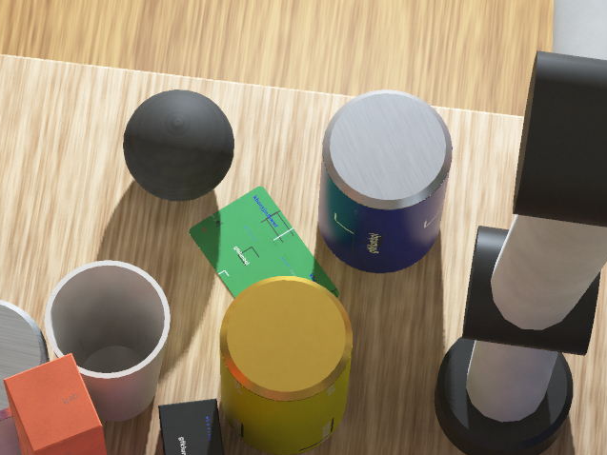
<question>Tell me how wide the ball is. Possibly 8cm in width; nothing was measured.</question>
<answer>Approx. 7cm.</answer>
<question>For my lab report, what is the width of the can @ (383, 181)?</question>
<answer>Approx. 7cm.</answer>
